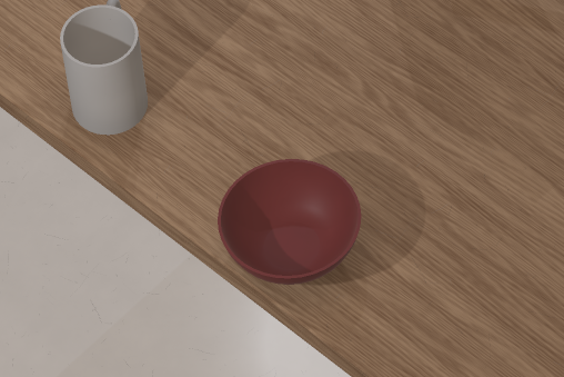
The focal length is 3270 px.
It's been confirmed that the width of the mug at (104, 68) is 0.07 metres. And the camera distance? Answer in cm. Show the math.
Real size = 7.0 cm (from the question)
Endpoints: (65, 74), (141, 61)
Apparent size = √((141 − 65)² + (74 − 61)²) = 77 px
Depth = focal length × real size ÷ apparent size = 3270 × 7.0 ÷ 77 = 297.3 cm
